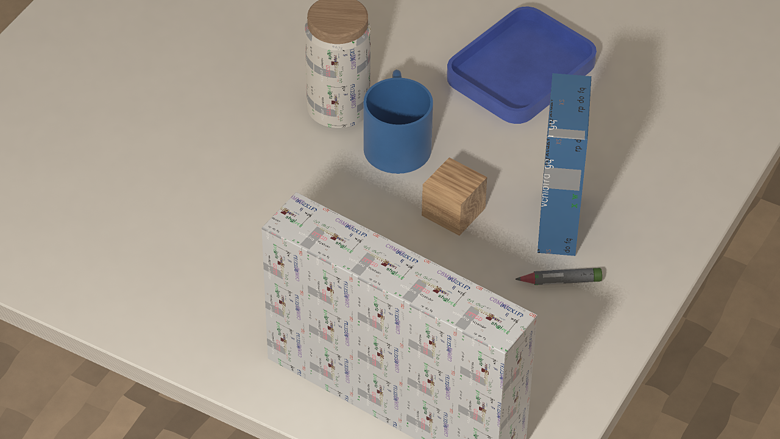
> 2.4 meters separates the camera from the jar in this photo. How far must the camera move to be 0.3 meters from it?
That would be 2.1 meters.
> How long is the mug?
The overall length of the mug works out to 0.11 meters.
